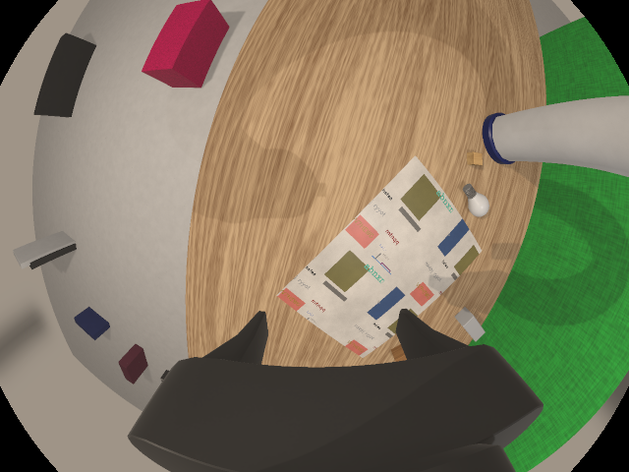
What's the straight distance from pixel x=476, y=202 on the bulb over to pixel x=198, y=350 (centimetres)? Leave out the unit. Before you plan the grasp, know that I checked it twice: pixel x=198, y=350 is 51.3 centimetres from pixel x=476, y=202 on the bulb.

51.3

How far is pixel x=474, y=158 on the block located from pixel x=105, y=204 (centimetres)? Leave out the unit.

191.6

